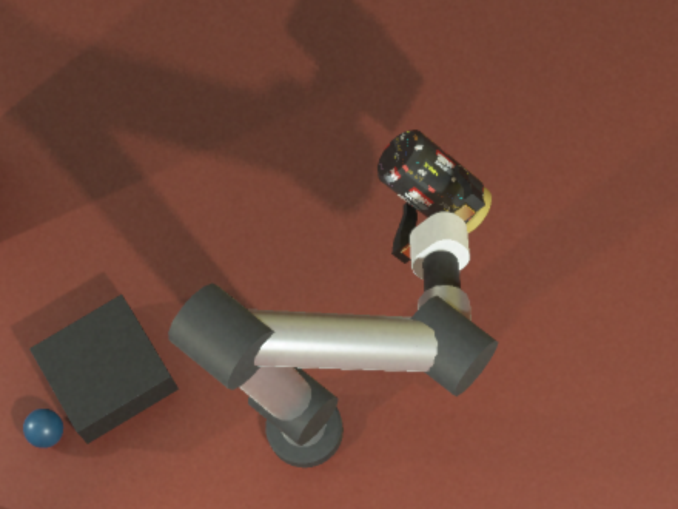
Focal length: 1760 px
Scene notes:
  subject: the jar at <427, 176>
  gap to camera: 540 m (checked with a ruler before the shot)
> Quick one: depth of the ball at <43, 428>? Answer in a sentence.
The depth is 2.48 m.
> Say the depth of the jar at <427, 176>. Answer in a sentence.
About 2.22 m, going by the photo. Is 540 m a typo?
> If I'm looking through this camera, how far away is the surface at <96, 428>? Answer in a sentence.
It's roughly 2.49 m from the lens.
